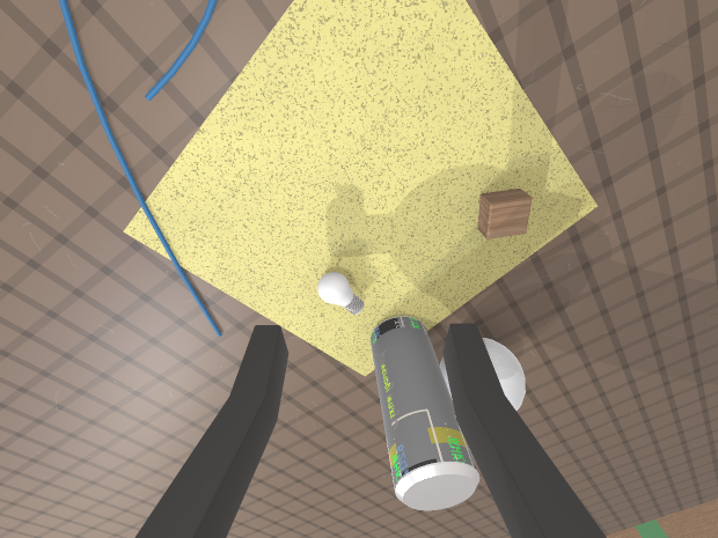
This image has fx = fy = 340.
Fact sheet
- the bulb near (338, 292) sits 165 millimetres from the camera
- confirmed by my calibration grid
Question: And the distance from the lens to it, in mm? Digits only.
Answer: 165

